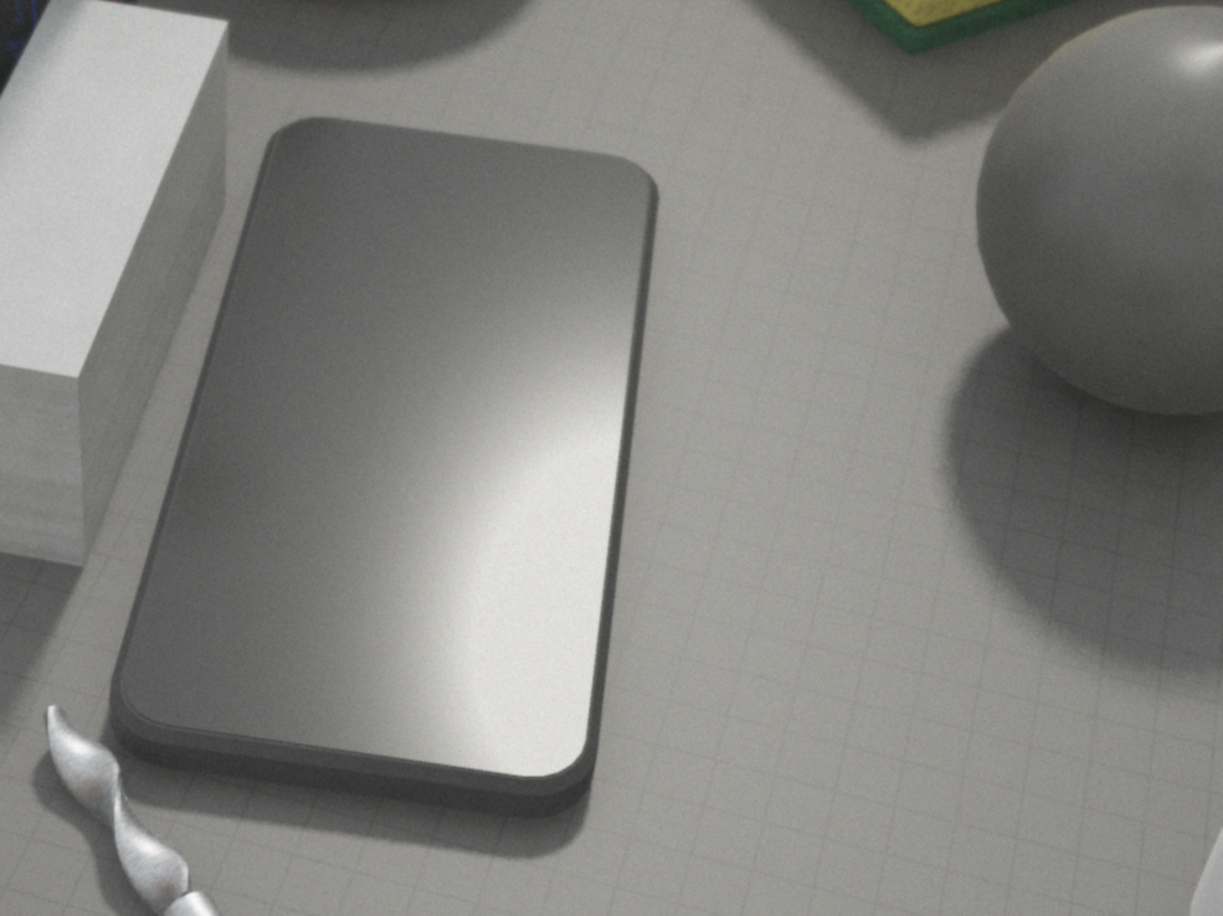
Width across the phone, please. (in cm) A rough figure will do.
7 centimetres
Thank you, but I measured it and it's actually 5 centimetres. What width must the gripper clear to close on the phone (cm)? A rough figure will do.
5 centimetres
